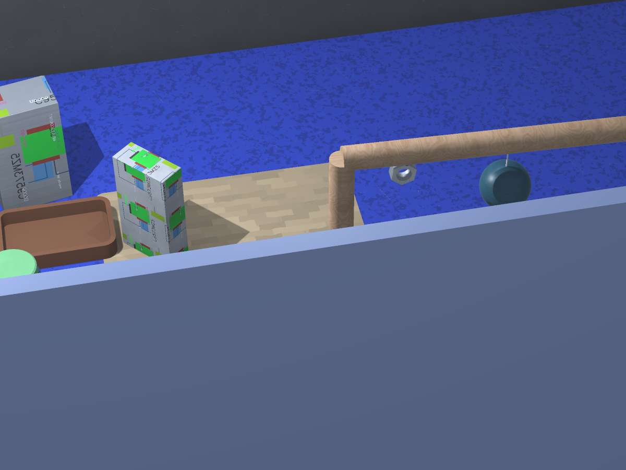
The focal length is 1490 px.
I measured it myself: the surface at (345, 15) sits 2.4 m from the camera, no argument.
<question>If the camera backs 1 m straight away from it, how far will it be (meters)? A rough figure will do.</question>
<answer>3.4 m</answer>
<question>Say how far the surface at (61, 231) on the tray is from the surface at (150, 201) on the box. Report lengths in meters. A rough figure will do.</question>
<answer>0.2 m</answer>
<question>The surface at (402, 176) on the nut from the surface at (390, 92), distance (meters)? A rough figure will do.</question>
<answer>0.7 m</answer>
